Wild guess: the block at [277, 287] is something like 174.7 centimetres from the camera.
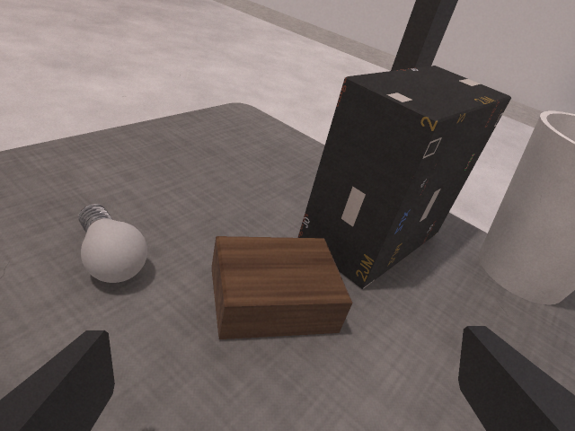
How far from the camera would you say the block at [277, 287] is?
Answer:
15.4 centimetres
